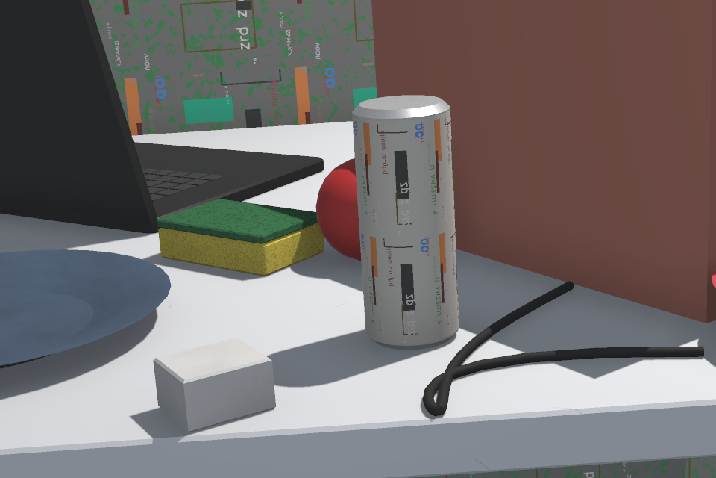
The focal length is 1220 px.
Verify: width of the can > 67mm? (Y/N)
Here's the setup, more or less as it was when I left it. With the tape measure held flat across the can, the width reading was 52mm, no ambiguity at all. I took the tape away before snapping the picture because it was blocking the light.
N.
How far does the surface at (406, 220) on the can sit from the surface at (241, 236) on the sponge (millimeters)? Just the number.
202
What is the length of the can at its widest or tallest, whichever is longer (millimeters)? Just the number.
138
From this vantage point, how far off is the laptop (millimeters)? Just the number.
926
